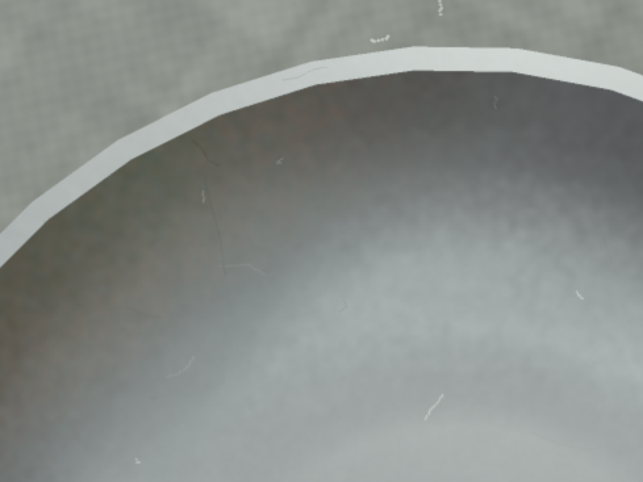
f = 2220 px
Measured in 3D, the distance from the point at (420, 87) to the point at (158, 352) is 46 mm.
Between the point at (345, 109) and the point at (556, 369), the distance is 41 mm.
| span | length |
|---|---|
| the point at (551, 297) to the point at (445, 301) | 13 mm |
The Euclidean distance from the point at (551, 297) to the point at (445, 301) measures 13 mm.
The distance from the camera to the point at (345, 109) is 261 mm.
